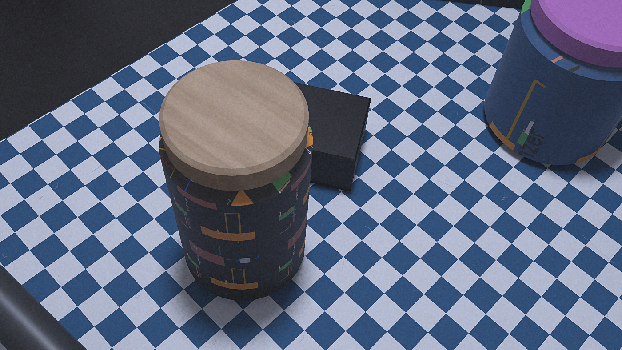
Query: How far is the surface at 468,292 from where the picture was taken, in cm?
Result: About 36.3 cm.
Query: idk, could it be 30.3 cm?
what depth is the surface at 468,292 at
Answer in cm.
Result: Somewhere near 36.3 cm.
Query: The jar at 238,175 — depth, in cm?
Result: About 25.4 cm from the camera.
